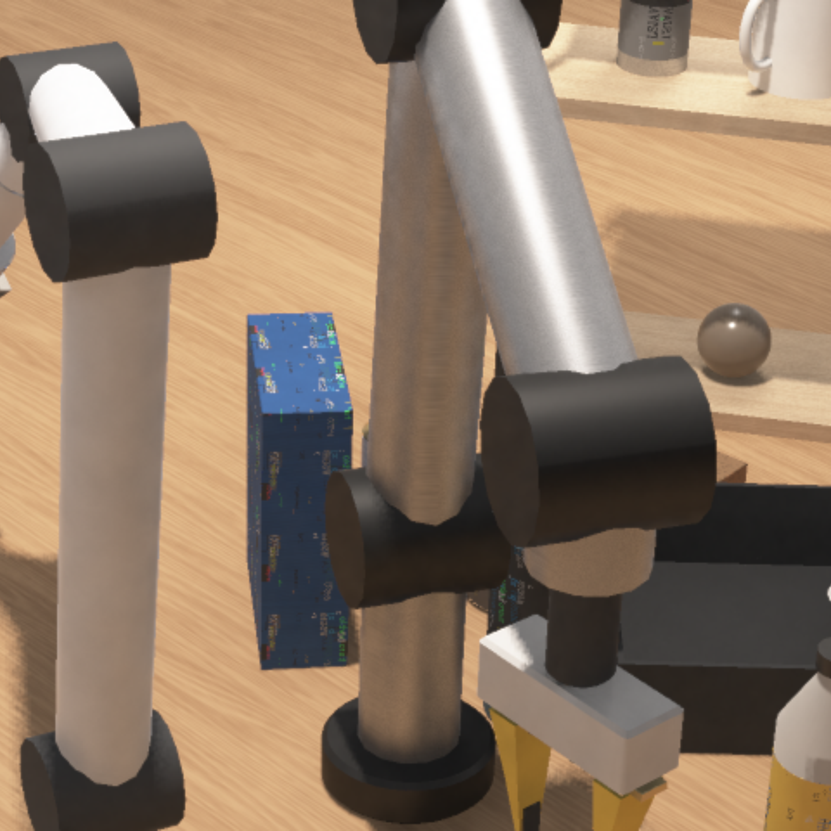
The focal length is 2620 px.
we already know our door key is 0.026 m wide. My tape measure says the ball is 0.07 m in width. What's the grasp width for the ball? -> 0.07 m
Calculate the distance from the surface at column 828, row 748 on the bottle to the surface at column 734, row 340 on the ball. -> about 0.77 m
